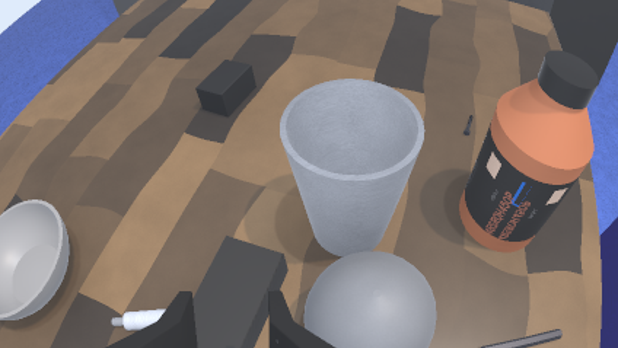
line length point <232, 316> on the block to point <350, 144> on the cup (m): 0.12
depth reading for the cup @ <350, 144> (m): 0.23
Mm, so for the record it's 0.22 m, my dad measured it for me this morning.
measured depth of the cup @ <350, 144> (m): 0.22
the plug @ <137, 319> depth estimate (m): 0.2
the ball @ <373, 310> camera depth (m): 0.14
